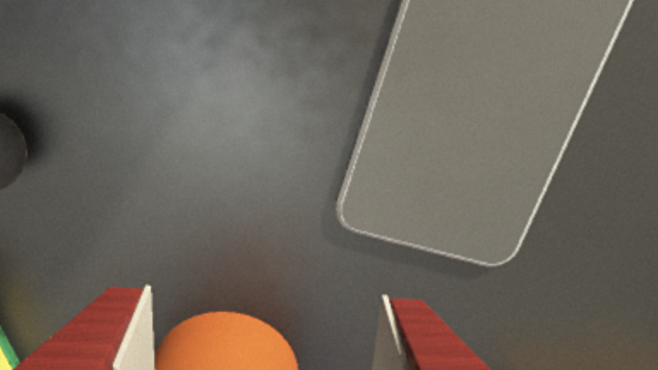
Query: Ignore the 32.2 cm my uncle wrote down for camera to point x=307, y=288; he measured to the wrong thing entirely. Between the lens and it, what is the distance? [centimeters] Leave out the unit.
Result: 25.2
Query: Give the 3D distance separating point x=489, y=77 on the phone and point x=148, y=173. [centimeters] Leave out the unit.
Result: 13.1
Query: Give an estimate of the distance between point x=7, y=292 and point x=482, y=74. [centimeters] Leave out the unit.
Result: 20.8
